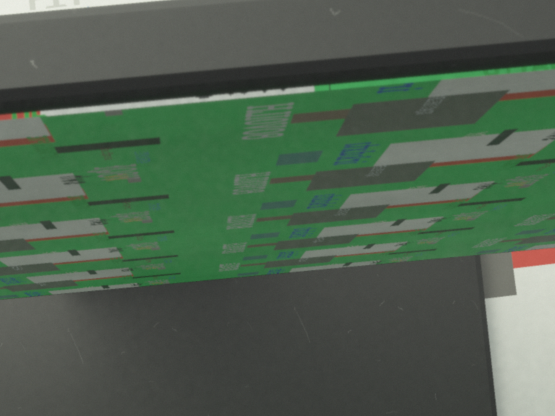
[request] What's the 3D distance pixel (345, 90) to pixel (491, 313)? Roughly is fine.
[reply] 18 inches
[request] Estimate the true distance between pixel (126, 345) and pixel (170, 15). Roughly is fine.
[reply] 18 inches
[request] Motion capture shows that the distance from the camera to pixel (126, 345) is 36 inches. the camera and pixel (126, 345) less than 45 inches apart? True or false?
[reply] True
